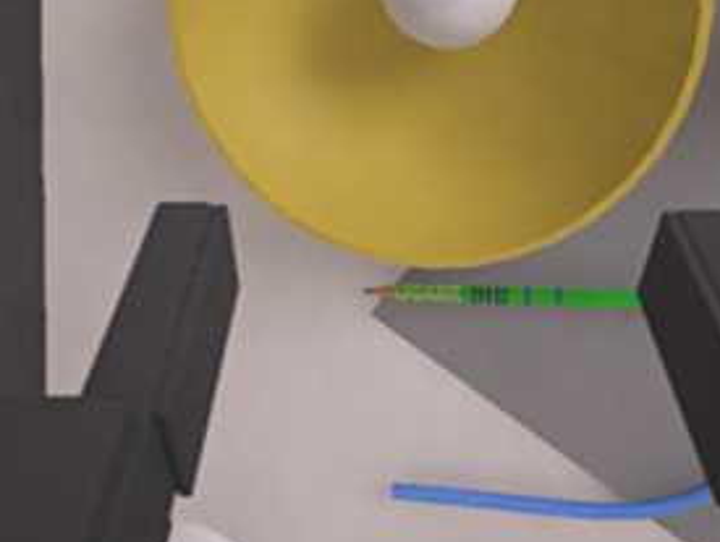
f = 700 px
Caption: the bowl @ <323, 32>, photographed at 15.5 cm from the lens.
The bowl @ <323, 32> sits 15.5 cm from the camera.
